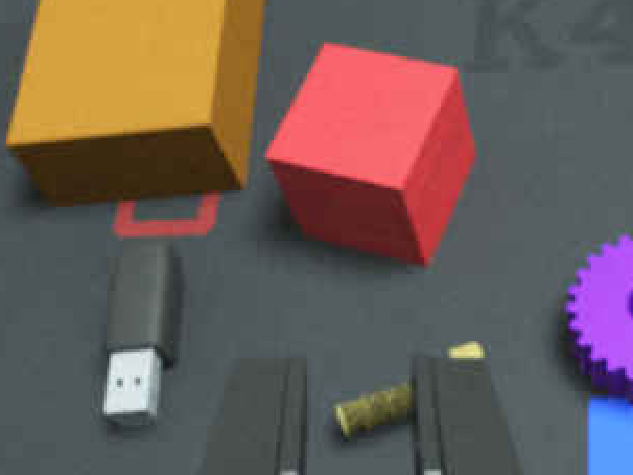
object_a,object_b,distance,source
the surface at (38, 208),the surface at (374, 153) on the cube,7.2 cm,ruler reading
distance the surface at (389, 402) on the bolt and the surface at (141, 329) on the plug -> Roughly 4.1 cm
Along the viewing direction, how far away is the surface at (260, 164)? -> Roughly 20.6 cm
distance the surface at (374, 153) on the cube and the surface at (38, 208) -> 7.2 cm
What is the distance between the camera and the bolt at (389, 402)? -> Roughly 16.9 cm
